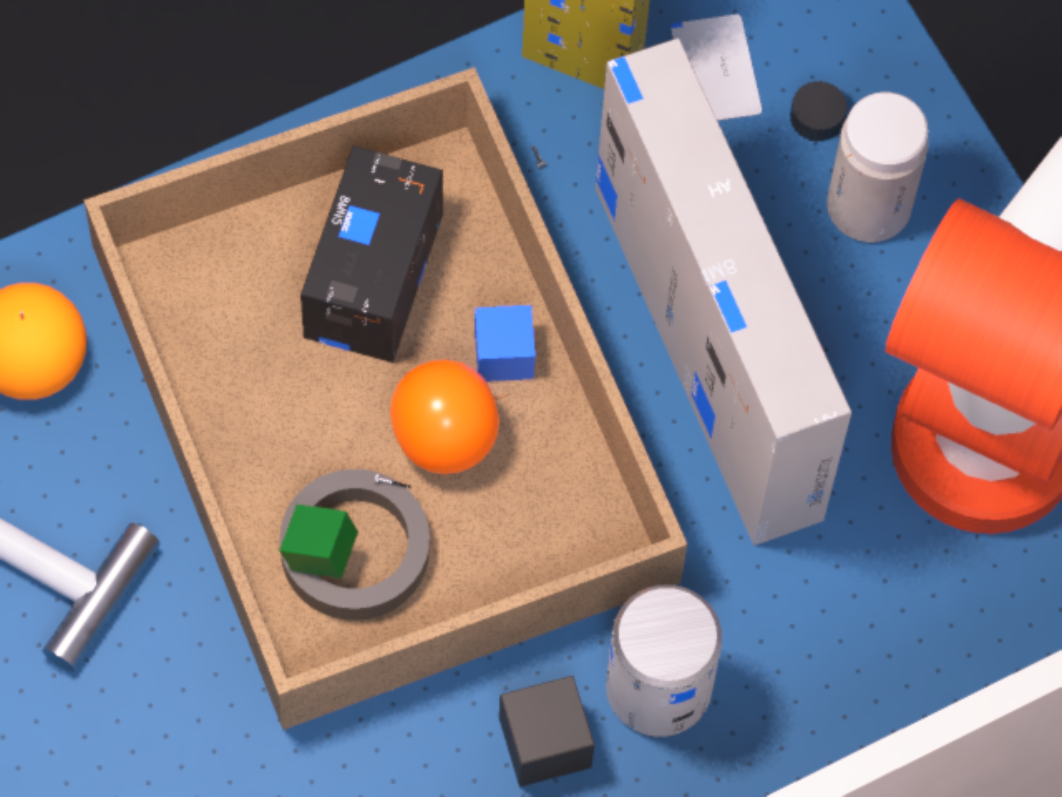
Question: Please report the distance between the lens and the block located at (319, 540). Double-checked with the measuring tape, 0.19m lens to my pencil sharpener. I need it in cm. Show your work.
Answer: Real size ≈ 4.6 cm
Endpoints: (287, 530), (350, 551)
Size in pixels = √((350 − 287)² + (551 − 530)²) = 66 px
Focal length ≈ 3800 px
Distance from the camera = focal length × real size ÷ size in pixels = 3800 × 4.6 ÷ 66 = 264.8 cm
